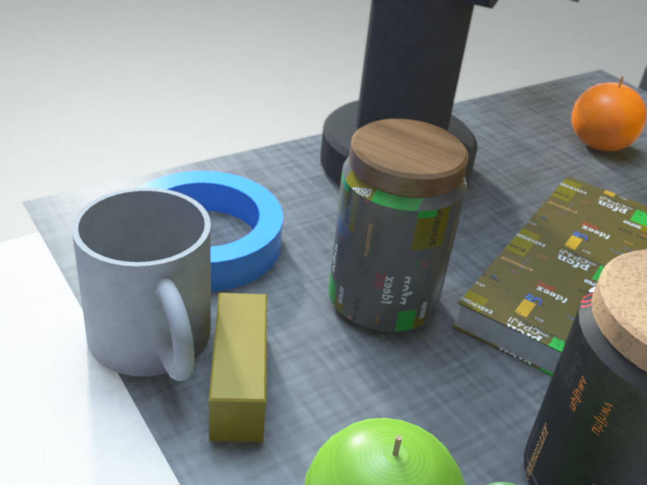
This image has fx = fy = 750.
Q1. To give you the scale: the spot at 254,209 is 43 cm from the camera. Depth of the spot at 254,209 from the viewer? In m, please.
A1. 0.43 m

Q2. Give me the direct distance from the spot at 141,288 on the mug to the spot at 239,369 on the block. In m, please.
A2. 0.053 m

